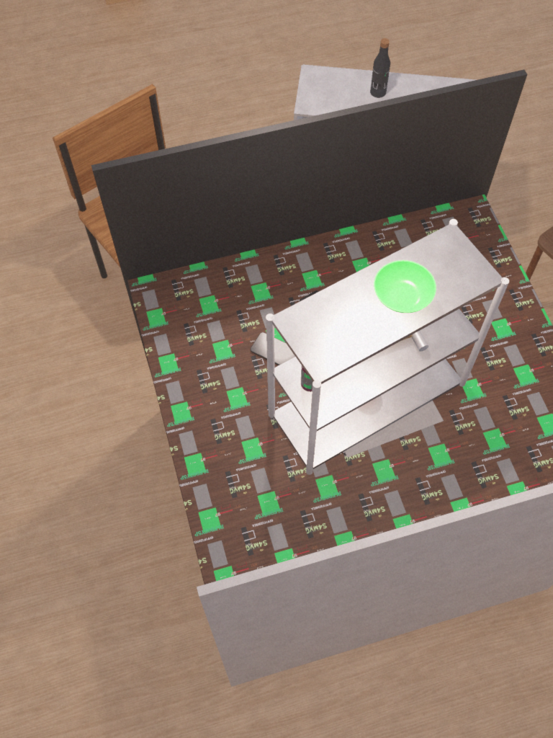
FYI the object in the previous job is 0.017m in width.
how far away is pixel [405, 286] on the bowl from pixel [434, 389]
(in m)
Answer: roughly 0.52 meters
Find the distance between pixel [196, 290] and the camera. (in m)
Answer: 2.53 meters from the camera.
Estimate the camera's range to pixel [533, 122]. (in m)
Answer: I'd say 4.11 meters.
